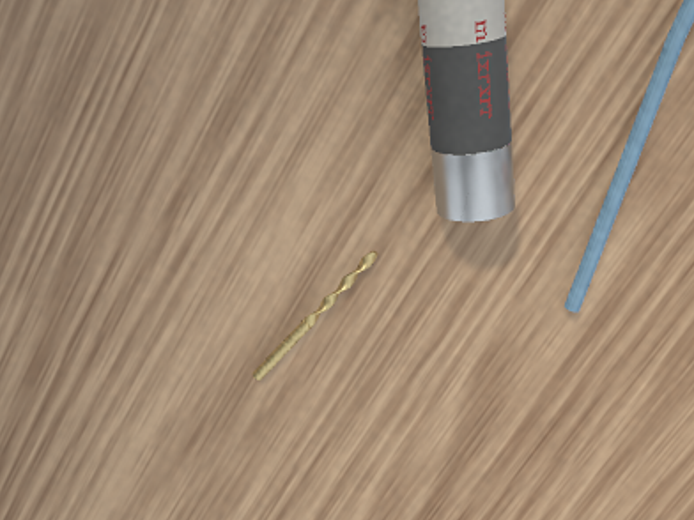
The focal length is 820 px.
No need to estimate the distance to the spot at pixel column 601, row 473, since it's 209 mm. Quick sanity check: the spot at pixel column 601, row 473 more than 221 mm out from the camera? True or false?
False
